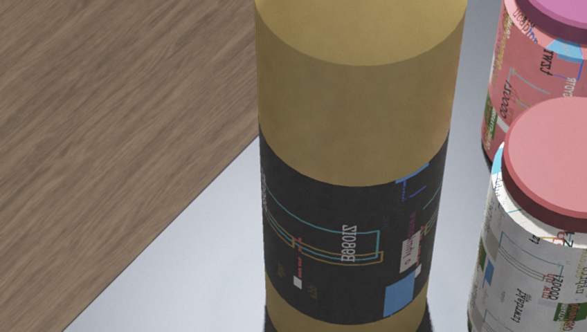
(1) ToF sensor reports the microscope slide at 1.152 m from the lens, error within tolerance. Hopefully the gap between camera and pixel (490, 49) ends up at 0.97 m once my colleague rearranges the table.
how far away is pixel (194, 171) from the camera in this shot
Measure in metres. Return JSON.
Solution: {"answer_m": 1.876}
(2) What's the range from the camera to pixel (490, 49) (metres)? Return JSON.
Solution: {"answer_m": 0.835}
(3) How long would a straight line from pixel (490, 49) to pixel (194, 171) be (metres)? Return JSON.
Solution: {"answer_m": 1.078}
